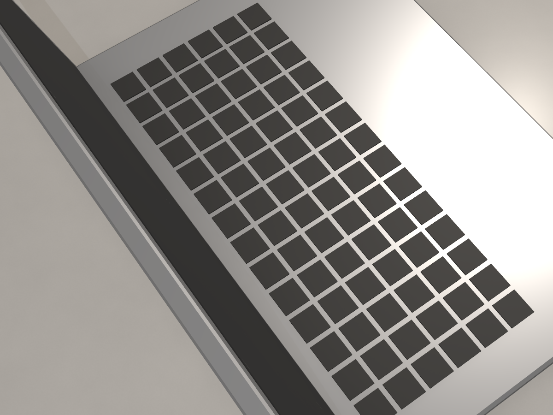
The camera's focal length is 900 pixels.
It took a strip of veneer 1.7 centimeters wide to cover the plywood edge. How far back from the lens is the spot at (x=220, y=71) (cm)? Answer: 56.1 cm
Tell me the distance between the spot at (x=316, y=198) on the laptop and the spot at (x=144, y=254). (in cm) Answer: 23 cm
